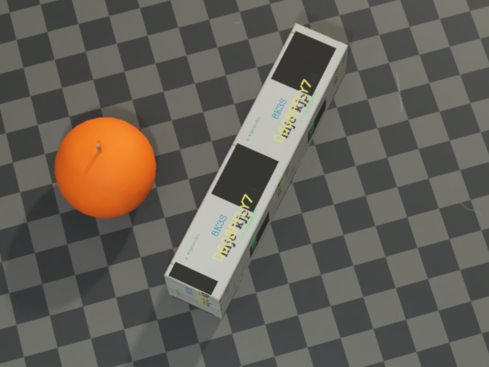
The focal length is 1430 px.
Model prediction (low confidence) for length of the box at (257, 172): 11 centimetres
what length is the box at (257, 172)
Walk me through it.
Depth ≈ 91.3 cm
Edges: (189, 304), (324, 36)
Apparent span = sqrt((324 - 189)^2 + (304 - 36)^2) = 300 px
Physical span = depth * apparent span / focal length = 91.3 * 300 / 1430 = 19.2 cm
